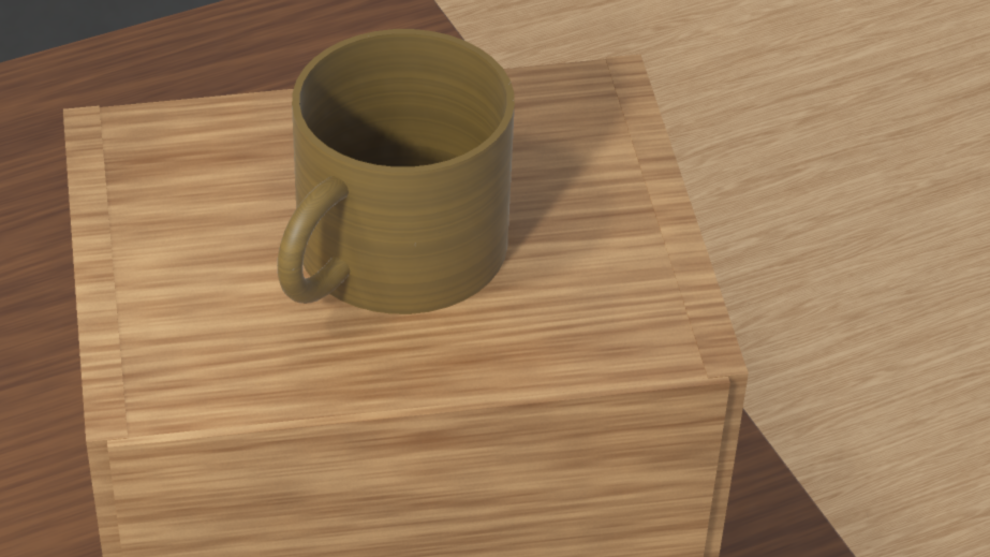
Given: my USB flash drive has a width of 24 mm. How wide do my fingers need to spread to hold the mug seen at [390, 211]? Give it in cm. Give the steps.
Distance from the camera ≈ 92.2 cm
Endpoints: (293, 161), (509, 181)
Apparent size = sqrt((509 - 293)^2 + (181 - 161)^2) = 217 px
Focal length ≈ 2340 px
True size = distance from the camera * apparent size / focal length = 92.2 * 217 / 2340 = 8.6 cm
